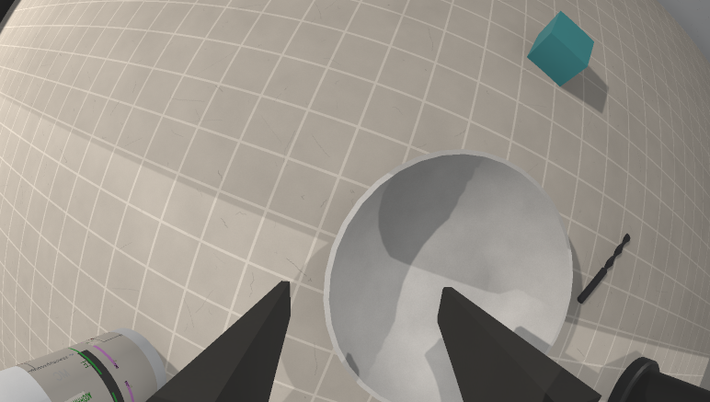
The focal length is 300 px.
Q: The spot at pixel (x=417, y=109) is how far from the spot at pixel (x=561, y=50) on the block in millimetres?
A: 144 mm
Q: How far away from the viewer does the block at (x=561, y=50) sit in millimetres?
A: 191 mm
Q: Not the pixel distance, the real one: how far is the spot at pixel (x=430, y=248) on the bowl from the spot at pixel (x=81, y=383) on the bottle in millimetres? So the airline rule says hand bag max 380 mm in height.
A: 241 mm
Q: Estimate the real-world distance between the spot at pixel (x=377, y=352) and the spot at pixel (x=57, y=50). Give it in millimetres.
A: 478 mm
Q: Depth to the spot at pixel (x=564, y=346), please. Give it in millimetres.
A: 197 mm
